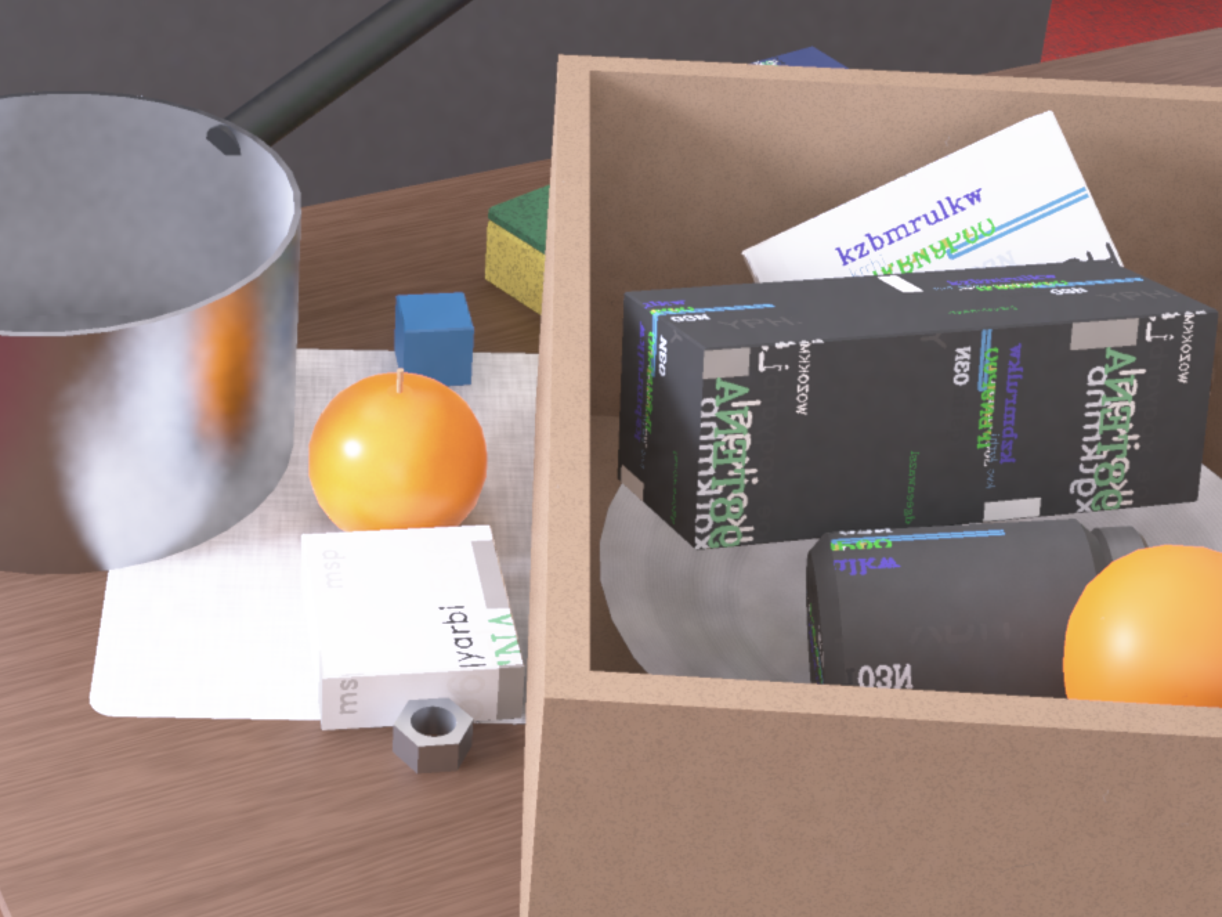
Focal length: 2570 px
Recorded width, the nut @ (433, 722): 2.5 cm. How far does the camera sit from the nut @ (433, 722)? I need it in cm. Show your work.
Real size = 2.5 cm, as given
Edges: (393, 735), (472, 735)
Size in the image = 472 - 393 = 79 px
Depth = focal length * real size / size in the image = 2570 * 2.5 / 79 = 81.3 cm
